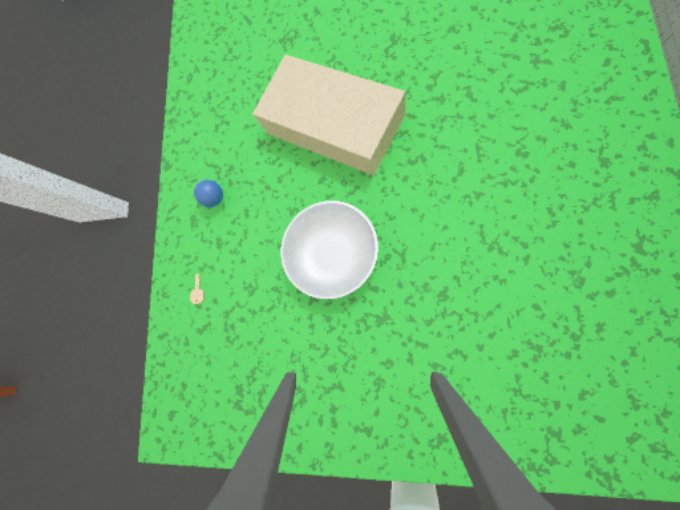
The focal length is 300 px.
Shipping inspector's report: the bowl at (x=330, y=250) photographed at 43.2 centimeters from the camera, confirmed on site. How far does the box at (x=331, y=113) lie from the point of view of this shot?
roughly 41.6 centimeters
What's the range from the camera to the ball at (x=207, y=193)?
roughly 45.1 centimeters
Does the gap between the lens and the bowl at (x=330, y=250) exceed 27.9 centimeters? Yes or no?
yes
